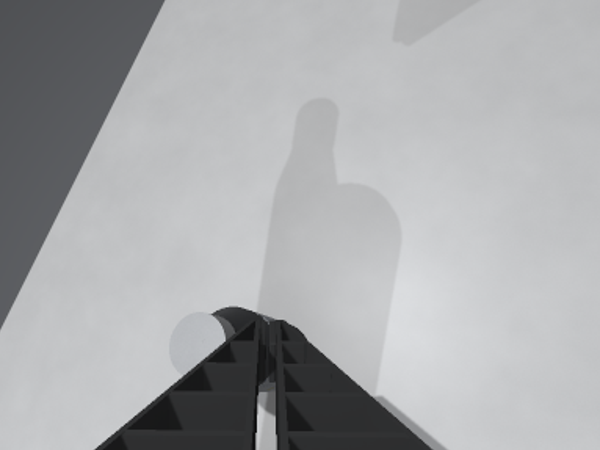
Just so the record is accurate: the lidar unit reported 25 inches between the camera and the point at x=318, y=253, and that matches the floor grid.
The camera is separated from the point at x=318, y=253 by 25 inches.
